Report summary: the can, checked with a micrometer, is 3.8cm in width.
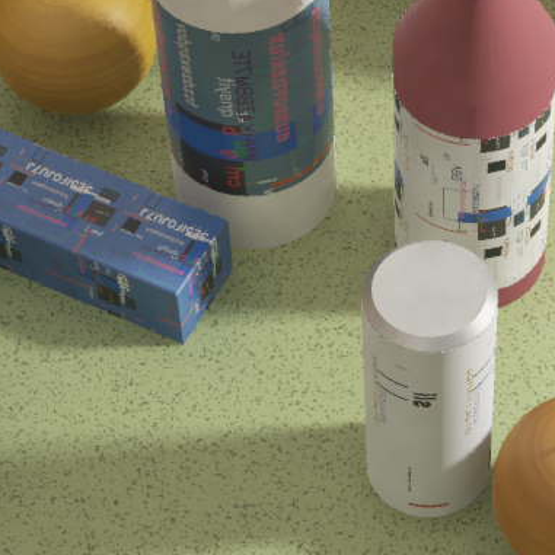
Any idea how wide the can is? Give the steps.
Real size = 3.8 cm (your figure)
There's nothing to calculate: the width is 3.8 cm.
